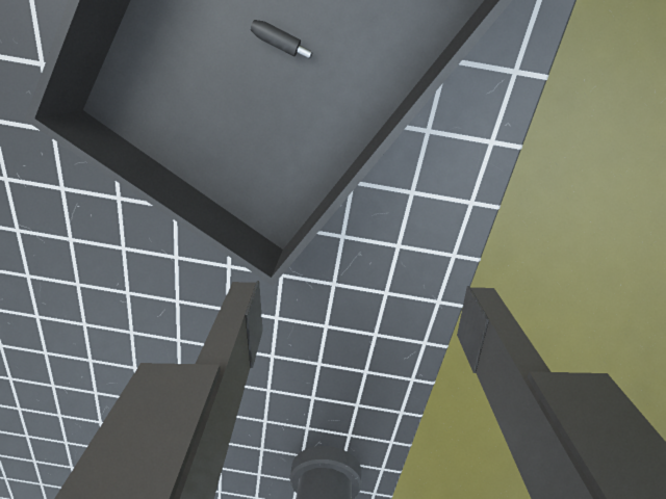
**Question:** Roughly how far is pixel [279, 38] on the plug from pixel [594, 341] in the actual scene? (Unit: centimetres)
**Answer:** 158.5 cm

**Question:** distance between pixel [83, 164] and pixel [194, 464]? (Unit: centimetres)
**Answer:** 35.3 cm

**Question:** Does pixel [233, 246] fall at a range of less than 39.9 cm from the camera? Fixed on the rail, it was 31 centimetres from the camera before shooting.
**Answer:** yep

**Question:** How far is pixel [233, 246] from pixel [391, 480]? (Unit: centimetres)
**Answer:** 38.8 cm

